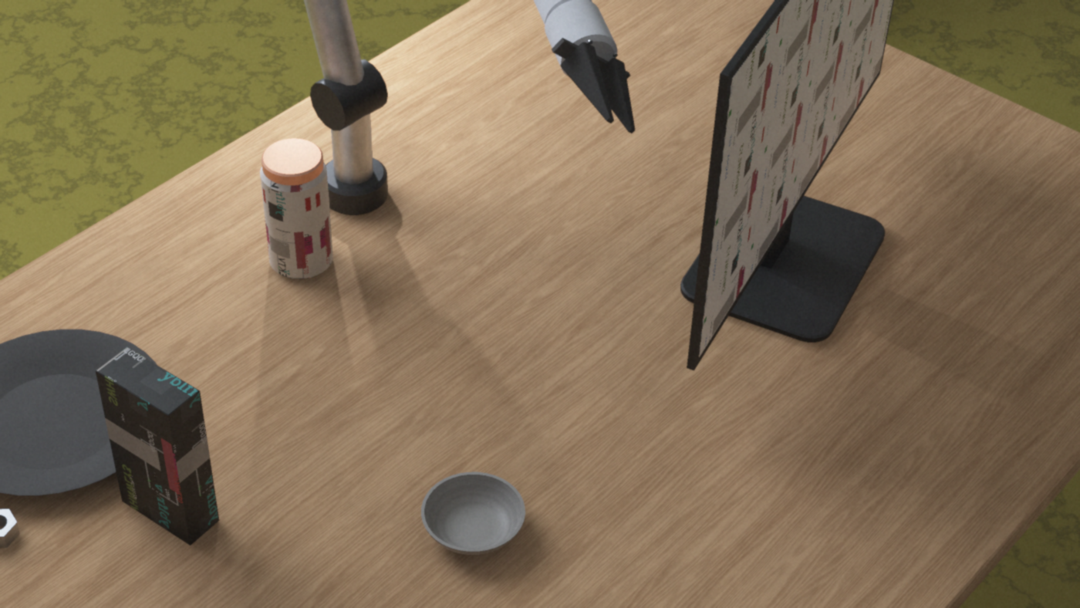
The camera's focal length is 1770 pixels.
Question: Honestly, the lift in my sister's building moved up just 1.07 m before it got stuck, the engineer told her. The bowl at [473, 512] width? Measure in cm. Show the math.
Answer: Depth ≈ 163.7 cm
Edges: (421, 513), (524, 513)
Size in pixels = 524 − 421 = 103 px
Physical size = depth × size in pixels ÷ focal length = 163.7 × 103 ÷ 1770 = 9.5 cm
